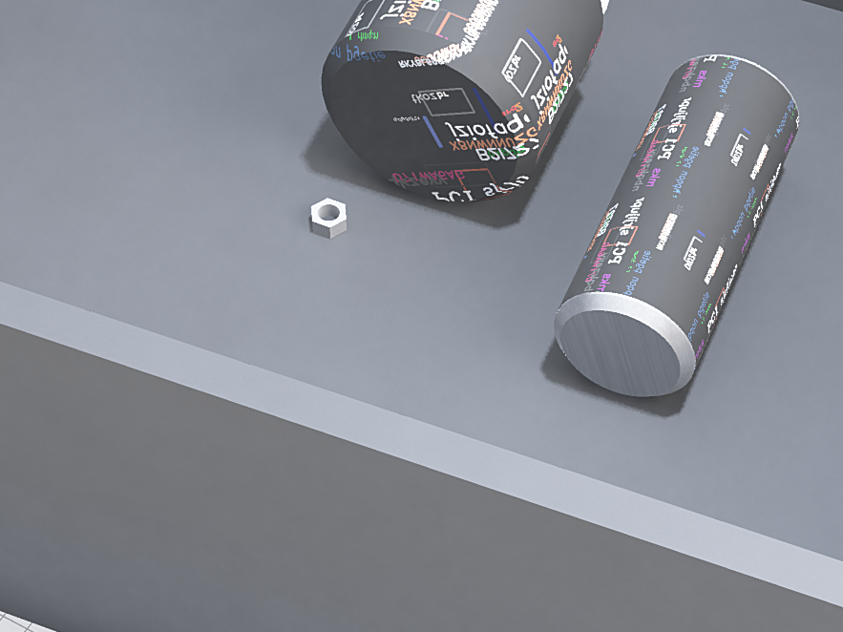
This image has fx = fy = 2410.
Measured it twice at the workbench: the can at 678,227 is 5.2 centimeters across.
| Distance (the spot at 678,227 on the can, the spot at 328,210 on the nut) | 14.6 centimeters. |
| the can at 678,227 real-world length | 13.9 centimeters. |
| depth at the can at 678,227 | 85.7 centimeters. |
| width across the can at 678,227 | 5.2 centimeters. |
